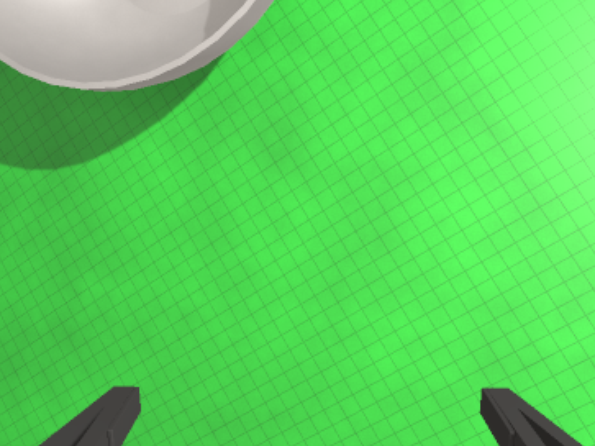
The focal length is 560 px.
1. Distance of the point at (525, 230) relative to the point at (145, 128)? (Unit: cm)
21.5 centimetres
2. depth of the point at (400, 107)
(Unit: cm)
29.4 centimetres
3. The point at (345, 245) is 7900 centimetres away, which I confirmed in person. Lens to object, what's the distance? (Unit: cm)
Roughly 29.9 centimetres. The 7900 centimetres figure must have the wrong number or unit.
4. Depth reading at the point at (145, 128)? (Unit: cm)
33.1 centimetres
